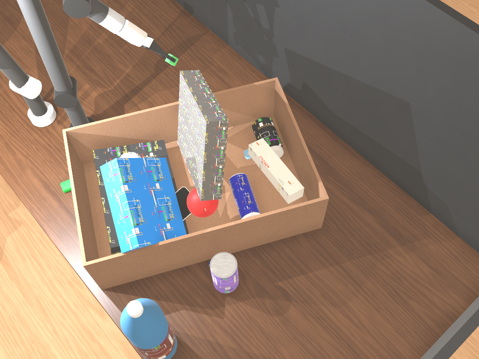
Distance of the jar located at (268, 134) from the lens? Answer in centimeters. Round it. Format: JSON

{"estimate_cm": 152}

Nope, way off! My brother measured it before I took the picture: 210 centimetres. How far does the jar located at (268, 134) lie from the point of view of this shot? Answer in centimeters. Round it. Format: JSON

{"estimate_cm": 210}

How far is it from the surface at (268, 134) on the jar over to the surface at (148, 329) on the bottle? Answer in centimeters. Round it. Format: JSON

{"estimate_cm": 93}

